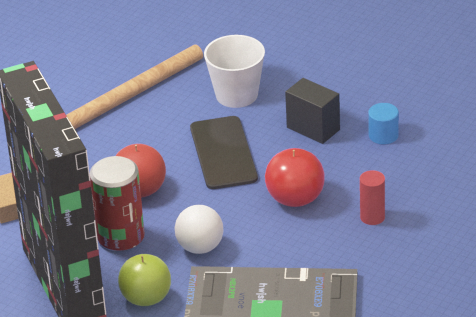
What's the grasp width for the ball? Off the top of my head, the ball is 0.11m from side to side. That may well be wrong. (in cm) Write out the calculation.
Depth ≈ 286.5 cm
Edge pixels: (174, 229), (223, 229)
Size in the image = 223 − 174 = 49 px
Focal length ≈ 2110 px
Real size = depth × size in the image / focal length = 286.5 × 49 / 2110 = 6.7 cm
